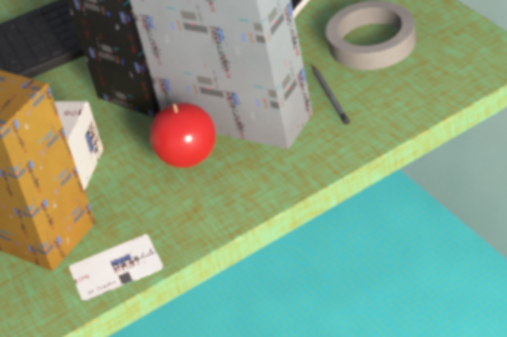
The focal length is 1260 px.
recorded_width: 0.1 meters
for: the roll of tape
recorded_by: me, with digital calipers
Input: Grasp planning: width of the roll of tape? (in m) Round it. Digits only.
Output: 0.1
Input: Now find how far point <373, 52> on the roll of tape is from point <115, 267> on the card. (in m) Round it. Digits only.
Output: 0.4
